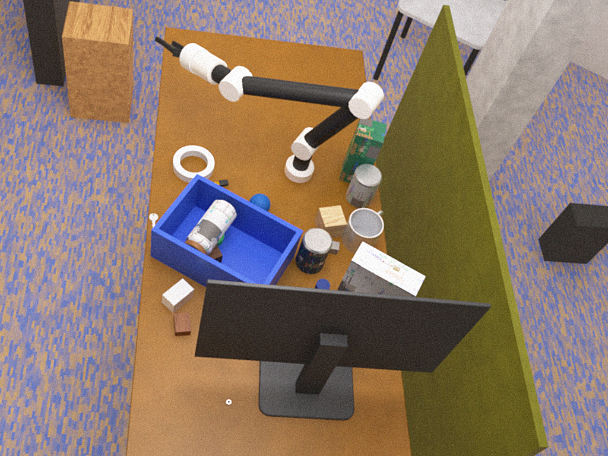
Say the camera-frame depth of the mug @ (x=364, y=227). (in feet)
Looks like 6.3ft.

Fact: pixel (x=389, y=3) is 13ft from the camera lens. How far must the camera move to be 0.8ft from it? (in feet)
That would be 12.2ft.

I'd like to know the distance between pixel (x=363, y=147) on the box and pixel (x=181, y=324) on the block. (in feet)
Straight line: 2.1ft.

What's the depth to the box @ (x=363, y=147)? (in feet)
6.2ft.

